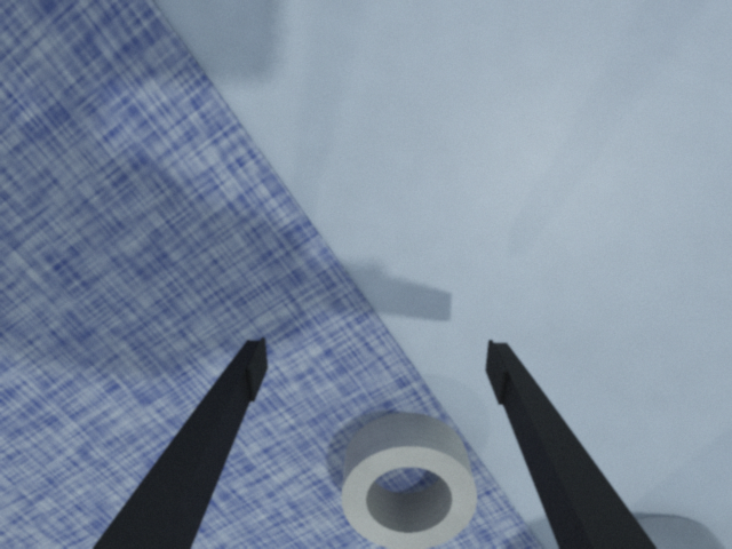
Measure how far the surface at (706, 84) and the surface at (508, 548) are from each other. About 19.5 cm.
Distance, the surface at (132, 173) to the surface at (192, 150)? About 2.2 cm.
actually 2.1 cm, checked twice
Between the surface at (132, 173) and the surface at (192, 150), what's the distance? 2.1 cm.
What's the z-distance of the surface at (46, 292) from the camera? About 15.8 cm.
